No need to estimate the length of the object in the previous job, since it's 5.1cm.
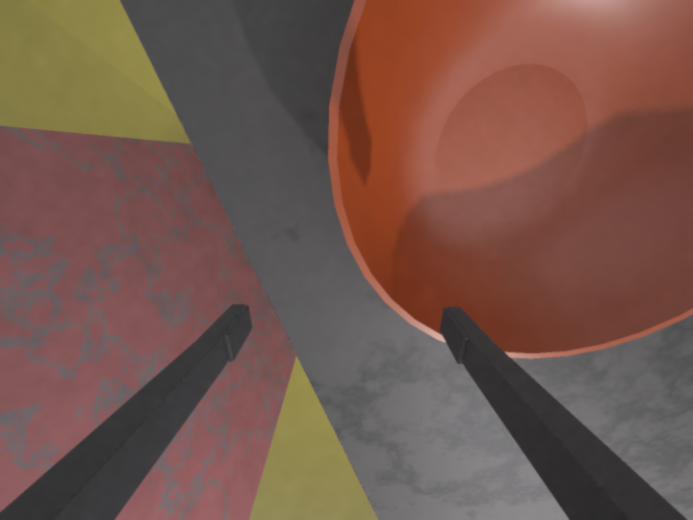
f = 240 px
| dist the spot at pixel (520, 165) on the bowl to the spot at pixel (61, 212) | 56.2cm |
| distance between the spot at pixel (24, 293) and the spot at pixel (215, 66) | 40.3cm |
